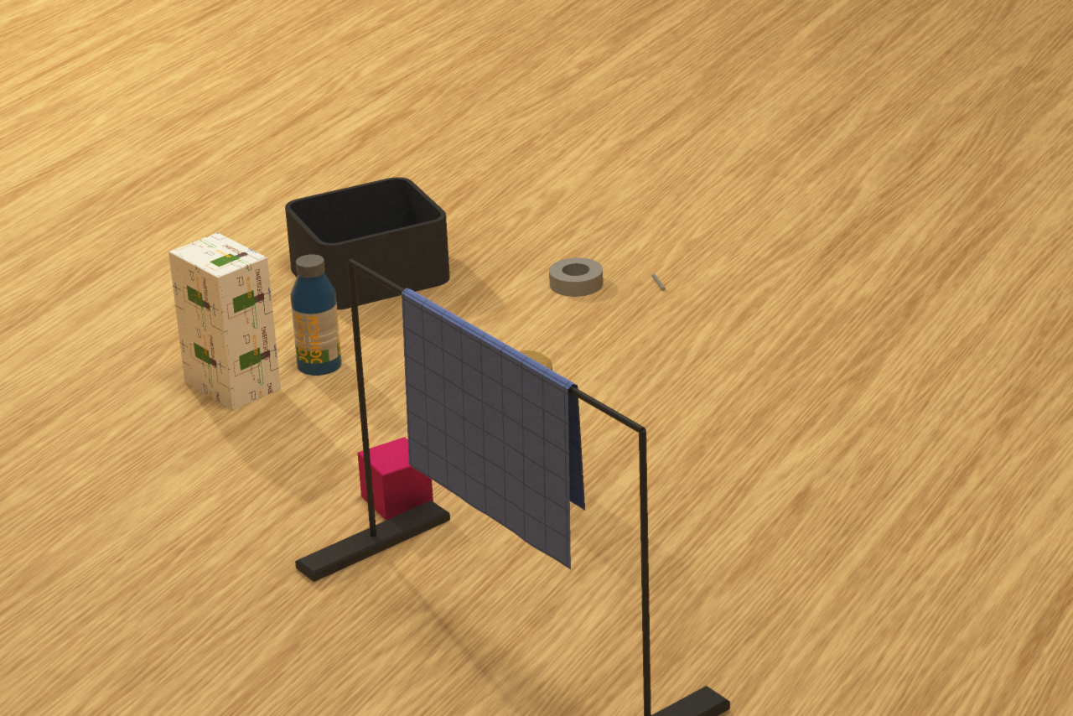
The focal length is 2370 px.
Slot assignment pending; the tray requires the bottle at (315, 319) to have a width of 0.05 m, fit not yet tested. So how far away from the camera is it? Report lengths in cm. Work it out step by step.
Real size ≈ 4.8 cm
Endpoints: (293, 317), (337, 313)
Size in pixels = √((337 − 293)² + (317 − 313)²) = 44 px
Distance = focal length × real size ÷ size in pixels = 2370 × 4.8 ÷ 44 = 258.5 cm
